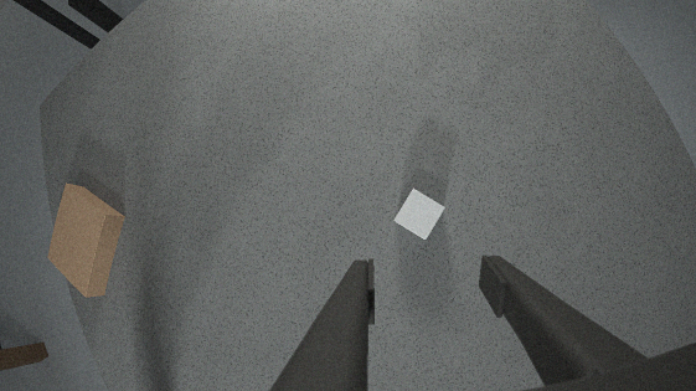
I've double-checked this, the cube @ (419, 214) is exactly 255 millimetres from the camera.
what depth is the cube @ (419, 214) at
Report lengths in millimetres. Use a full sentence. Seen from the camera, the cube @ (419, 214) lies at a depth of 255 millimetres.
